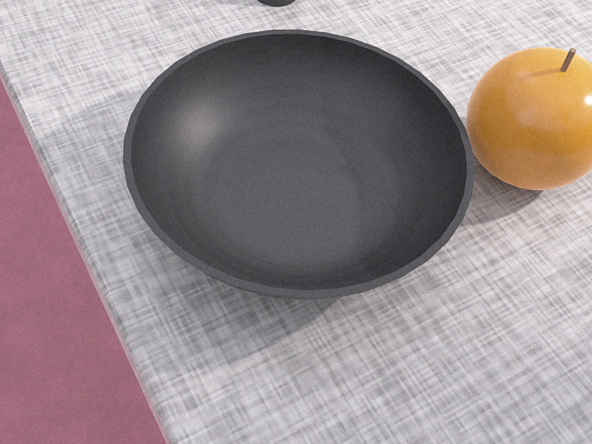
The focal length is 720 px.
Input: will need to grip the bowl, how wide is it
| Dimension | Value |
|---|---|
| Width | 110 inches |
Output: That 110 inches doesn't fit this picture. I'd estimate 5.3 inches.
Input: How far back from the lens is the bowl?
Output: It's 12.3 inches away.
